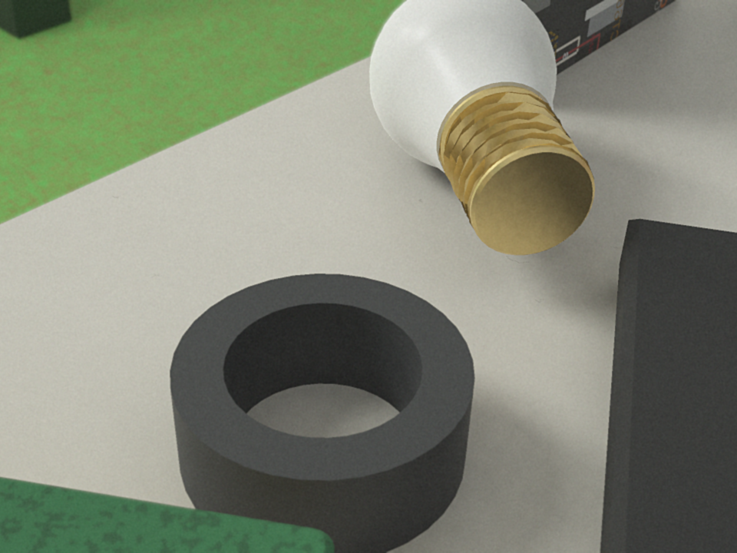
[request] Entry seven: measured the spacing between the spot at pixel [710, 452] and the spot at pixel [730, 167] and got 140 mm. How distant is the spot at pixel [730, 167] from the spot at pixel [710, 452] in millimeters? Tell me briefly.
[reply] From what you told me, 140 mm.
